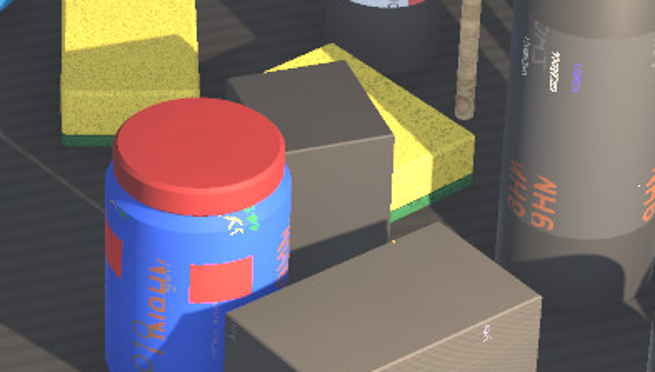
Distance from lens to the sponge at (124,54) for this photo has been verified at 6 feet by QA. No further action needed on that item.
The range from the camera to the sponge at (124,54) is 6 feet.
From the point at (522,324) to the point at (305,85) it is 0.5 feet.
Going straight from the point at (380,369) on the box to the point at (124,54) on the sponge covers 1.1 feet.
